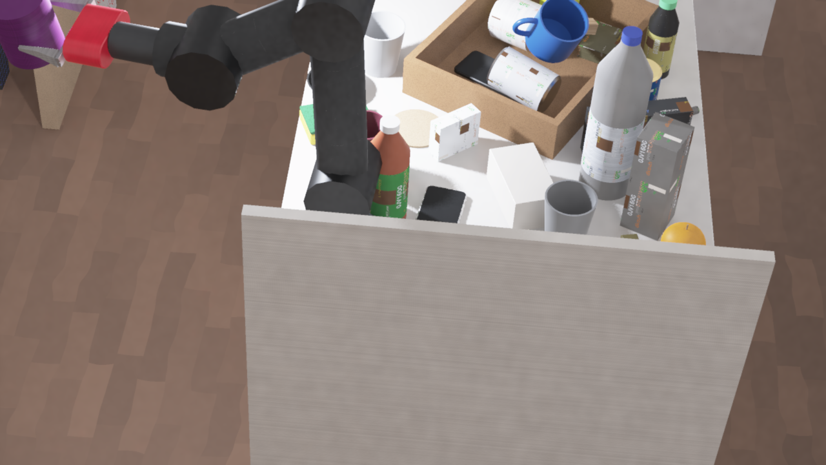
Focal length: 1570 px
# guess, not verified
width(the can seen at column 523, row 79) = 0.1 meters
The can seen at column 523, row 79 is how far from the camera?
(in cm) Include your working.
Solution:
Real size ≈ 7.2 cm
Edge pixels: (513, 98), (534, 61)
Apparent size = sqrt((534 - 513)^2 + (98 - 61)^2) = 43 px
Distance = focal length * real size / apparent size = 1570 * 7.2 / 43 = 262.9 cm
